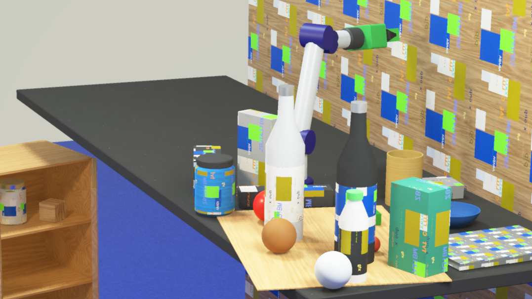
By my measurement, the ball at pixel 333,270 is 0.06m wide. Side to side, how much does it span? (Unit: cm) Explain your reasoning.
True span = 6.0 cm (from the question)
So the width is 6.0 cm.
